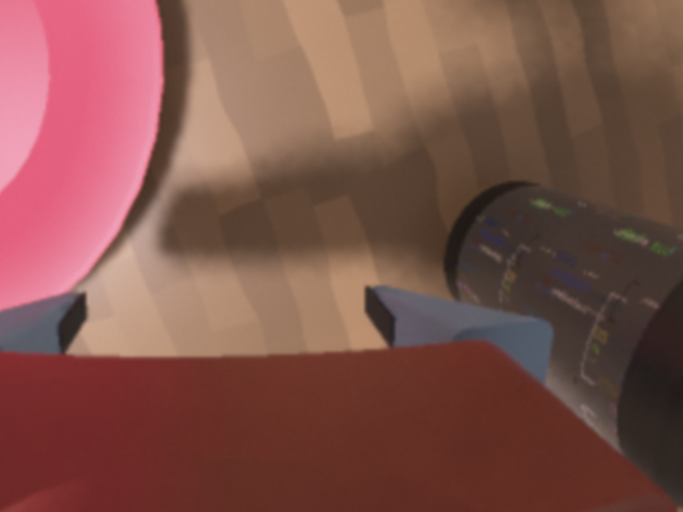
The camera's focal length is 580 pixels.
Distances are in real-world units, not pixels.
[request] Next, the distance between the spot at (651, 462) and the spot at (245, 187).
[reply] 0.166 m
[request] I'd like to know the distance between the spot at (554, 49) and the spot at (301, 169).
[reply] 0.122 m
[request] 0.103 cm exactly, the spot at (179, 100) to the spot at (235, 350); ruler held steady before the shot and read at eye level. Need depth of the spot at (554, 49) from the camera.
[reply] 0.231 m
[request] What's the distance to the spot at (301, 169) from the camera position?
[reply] 0.221 m
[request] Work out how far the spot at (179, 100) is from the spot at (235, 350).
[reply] It looks closer to 0.103 m, so I'd double-check that 0.103 cm.
